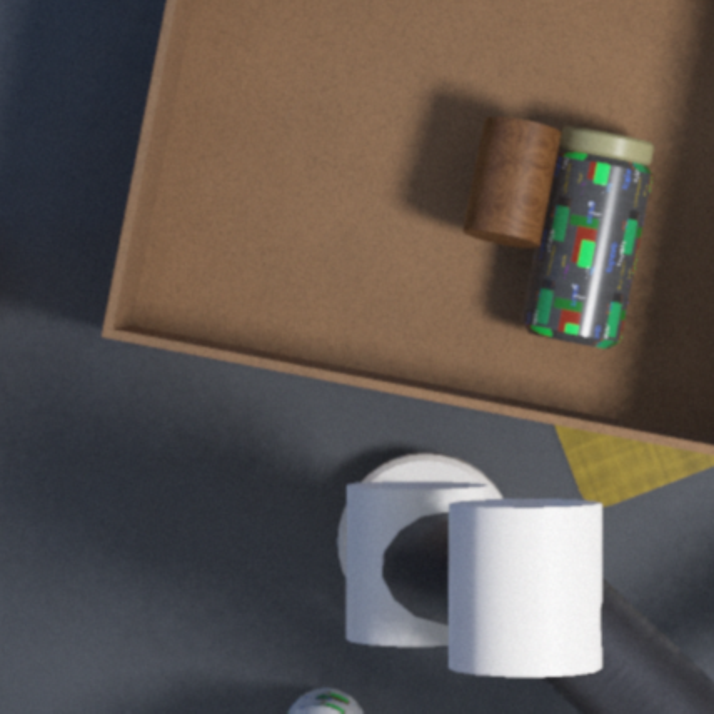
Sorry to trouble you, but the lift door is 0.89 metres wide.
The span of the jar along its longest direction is 0.13 metres.
